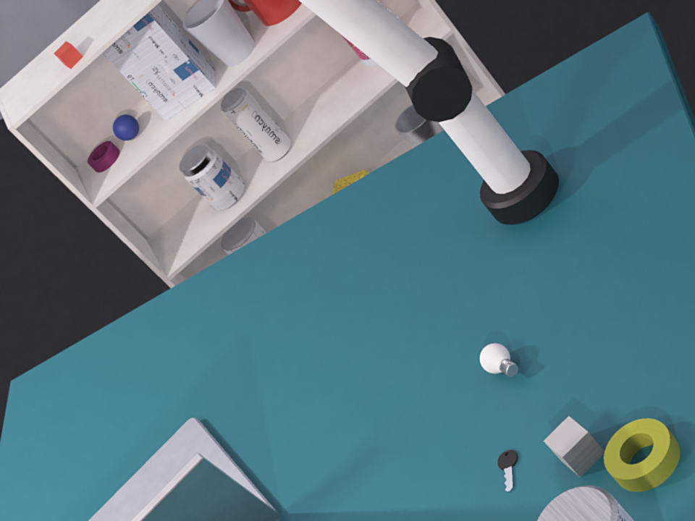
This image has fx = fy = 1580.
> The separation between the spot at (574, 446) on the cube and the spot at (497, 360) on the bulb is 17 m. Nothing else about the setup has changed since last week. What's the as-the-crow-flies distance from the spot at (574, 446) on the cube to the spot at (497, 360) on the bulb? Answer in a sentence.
17 m can't be right. It looks like about 17 centimeters.
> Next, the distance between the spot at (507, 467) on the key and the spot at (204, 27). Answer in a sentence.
I'd say 122 centimeters.
